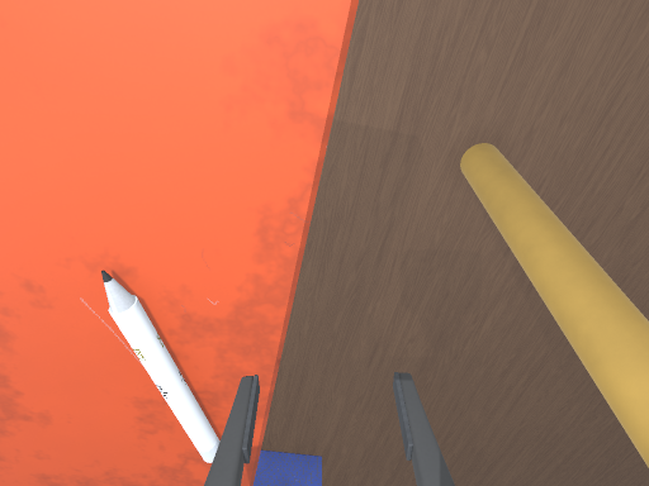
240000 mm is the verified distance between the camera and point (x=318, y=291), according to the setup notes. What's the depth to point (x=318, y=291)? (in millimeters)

240000 mm can't be right. It looks like about 1207 mm.

